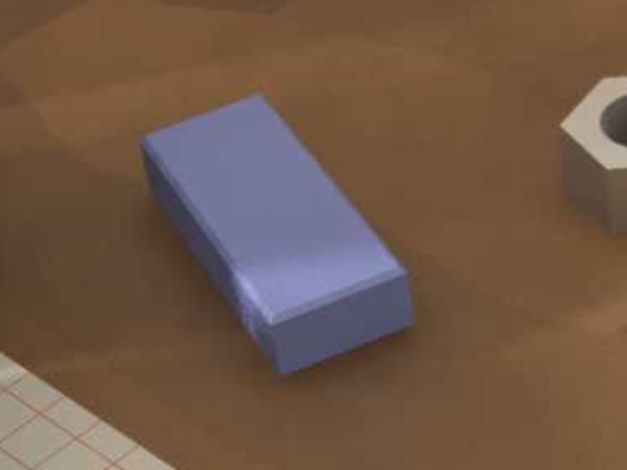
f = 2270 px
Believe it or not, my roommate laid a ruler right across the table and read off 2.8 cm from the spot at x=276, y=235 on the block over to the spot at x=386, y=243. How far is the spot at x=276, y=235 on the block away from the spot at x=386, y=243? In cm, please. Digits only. 2.8
